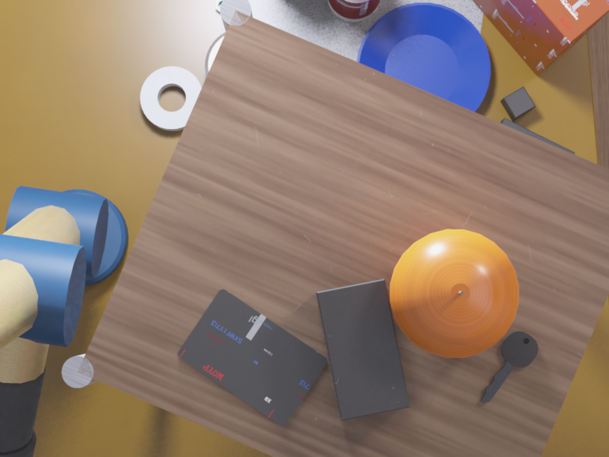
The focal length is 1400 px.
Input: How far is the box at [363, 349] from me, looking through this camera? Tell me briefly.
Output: Looks like 896 mm.
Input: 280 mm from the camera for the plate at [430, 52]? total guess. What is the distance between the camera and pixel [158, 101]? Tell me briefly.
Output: 1567 mm or so.
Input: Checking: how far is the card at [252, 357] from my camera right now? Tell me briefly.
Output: Close to 930 mm.
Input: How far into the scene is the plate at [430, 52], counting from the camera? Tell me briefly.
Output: It's 1573 mm away.
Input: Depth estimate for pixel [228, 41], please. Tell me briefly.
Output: Estimated at 942 mm.
